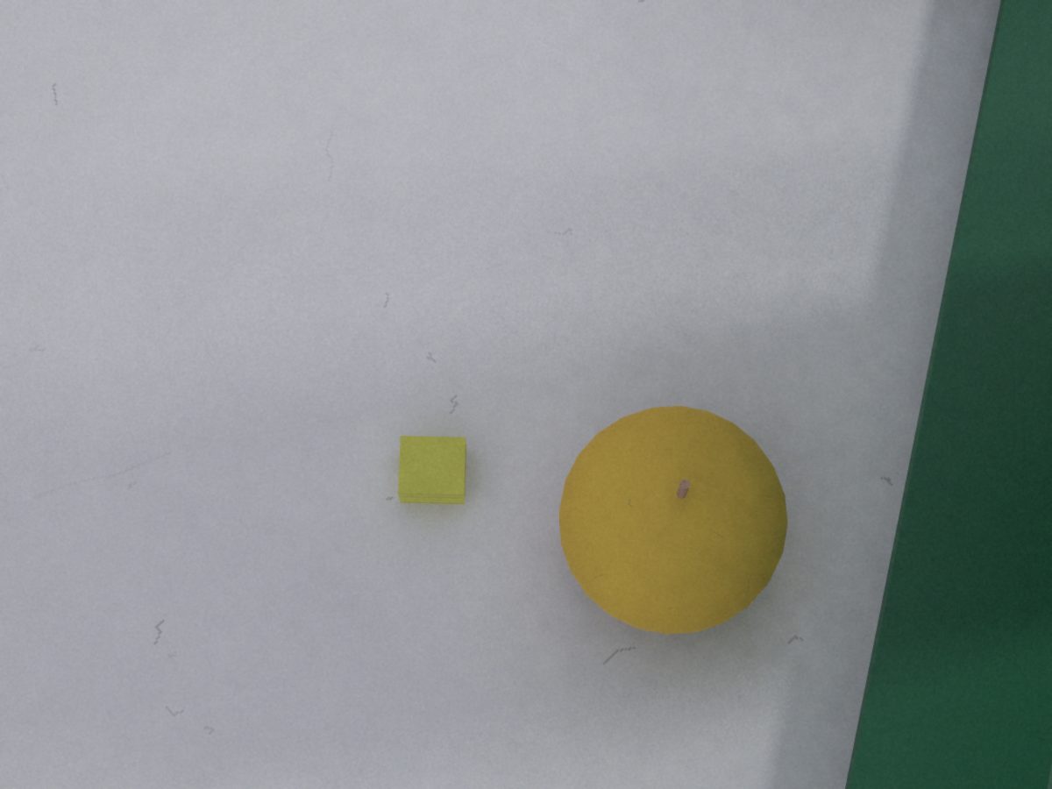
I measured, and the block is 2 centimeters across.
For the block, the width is 2 centimeters.
